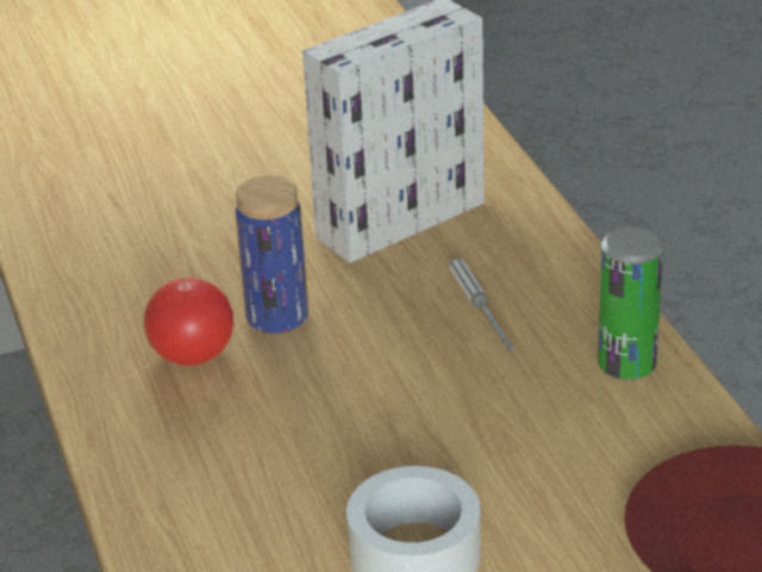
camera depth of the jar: 1.67 m
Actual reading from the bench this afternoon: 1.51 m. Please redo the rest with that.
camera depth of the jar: 1.51 m
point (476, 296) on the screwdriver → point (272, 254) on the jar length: 0.18 m
